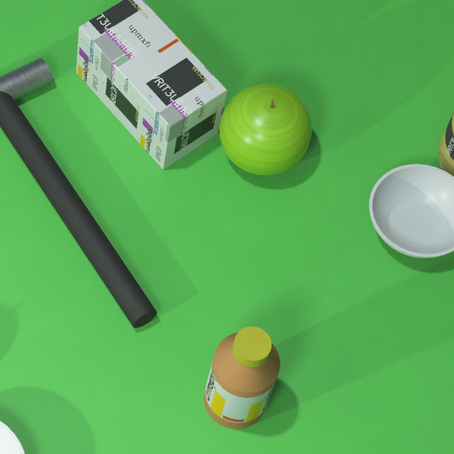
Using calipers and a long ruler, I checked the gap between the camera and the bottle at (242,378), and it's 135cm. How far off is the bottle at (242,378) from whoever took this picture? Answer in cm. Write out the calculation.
Depth = 135.0 cm (from the question)
So the depth is 135.0 cm.
